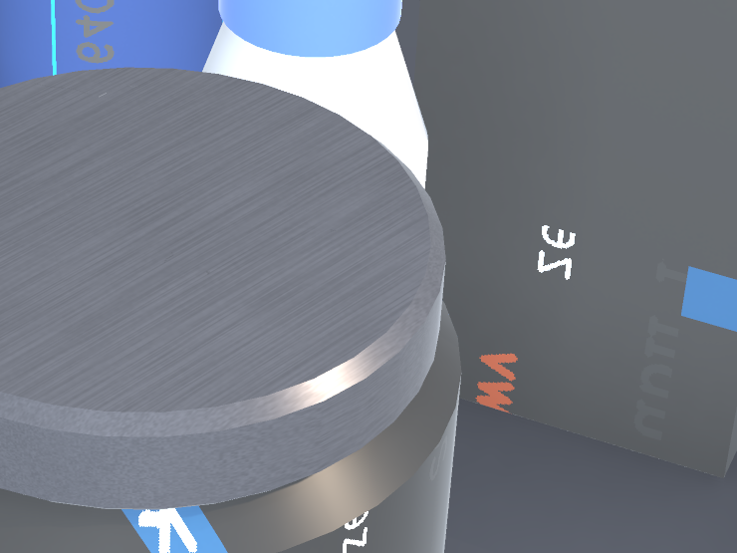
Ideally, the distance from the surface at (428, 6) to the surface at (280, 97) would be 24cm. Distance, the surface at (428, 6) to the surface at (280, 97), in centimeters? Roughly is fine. ~13cm
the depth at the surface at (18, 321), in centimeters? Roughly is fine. ~31cm
